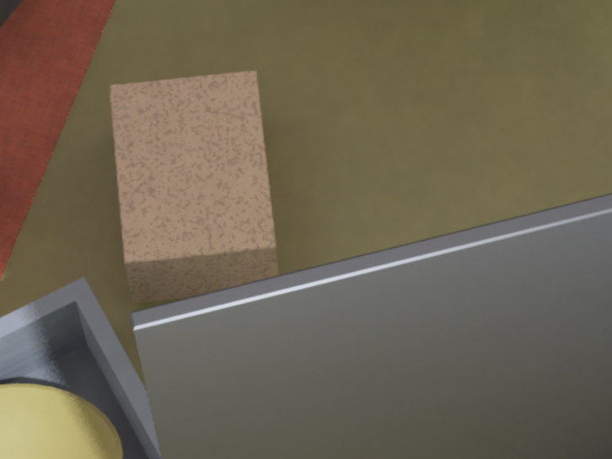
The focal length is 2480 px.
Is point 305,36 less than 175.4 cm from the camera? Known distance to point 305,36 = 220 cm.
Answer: No
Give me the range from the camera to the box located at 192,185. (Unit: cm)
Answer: Approx. 204.6 cm
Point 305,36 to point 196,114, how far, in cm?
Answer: Approx. 17.4 cm
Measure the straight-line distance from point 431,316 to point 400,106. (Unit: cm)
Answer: Approx. 74.5 cm
